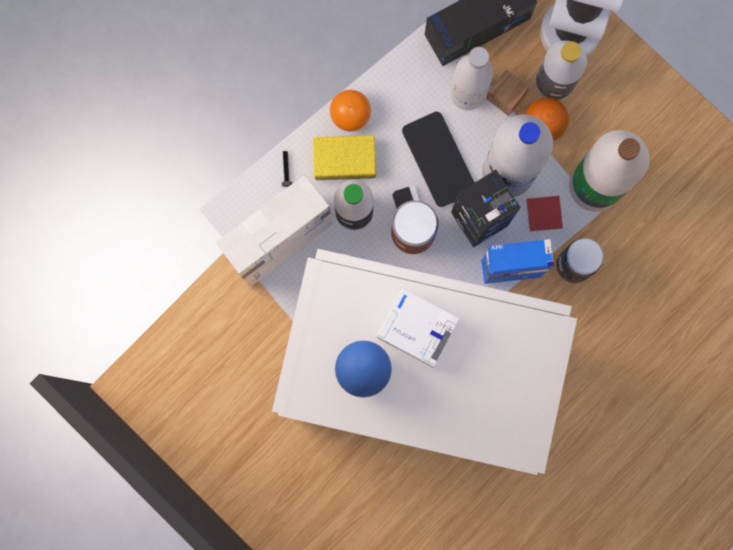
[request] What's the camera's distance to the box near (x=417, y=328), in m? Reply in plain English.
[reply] I'd estimate 1.82 metres.
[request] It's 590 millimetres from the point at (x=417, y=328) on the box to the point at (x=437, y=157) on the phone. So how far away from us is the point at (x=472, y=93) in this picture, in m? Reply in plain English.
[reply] The camera is 2.23 metres from the point at (x=472, y=93).
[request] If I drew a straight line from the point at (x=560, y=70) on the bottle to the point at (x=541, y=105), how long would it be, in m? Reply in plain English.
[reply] I get 0.1 metres.
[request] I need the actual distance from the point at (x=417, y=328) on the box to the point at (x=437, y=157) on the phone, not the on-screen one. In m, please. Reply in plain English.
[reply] 0.59 metres, going by the figure you gave.
